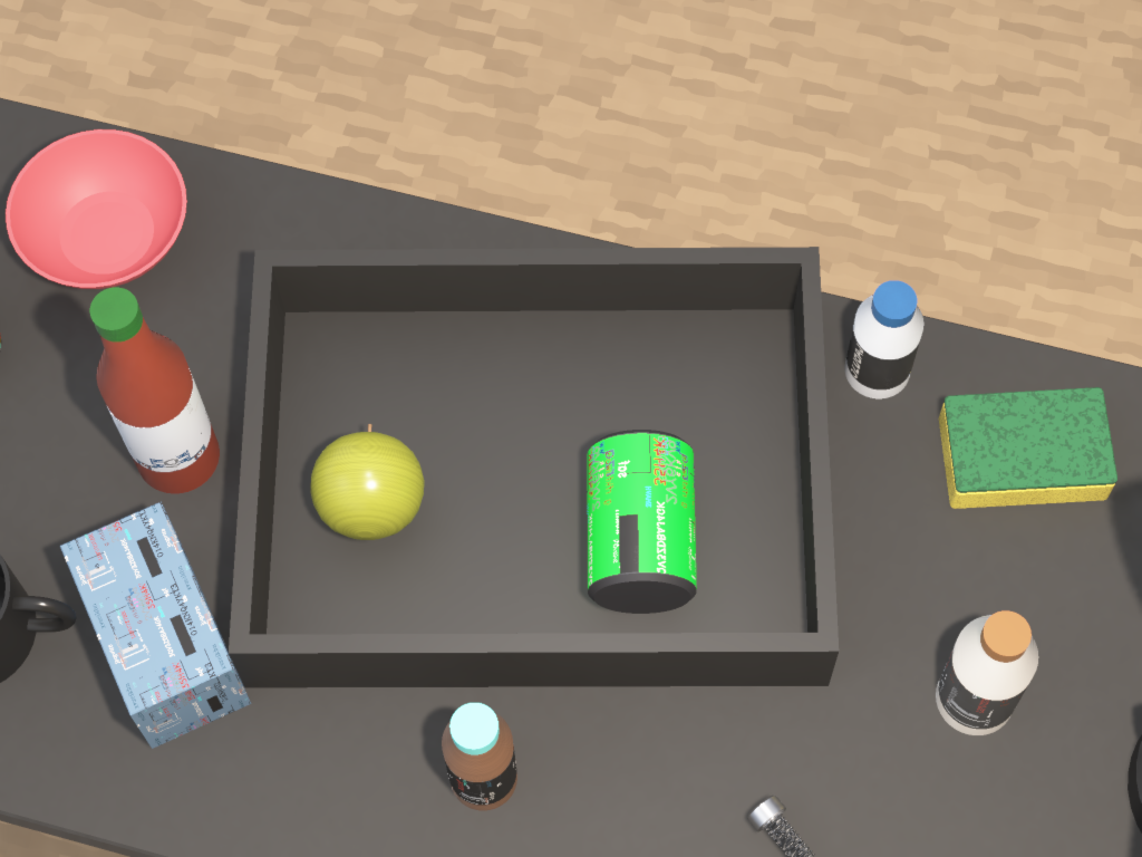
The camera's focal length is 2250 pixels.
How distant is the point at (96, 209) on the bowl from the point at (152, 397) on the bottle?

0.28 metres

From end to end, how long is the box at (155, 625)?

0.15 metres

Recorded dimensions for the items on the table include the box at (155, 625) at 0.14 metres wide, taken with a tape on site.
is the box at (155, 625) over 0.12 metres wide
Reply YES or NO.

YES

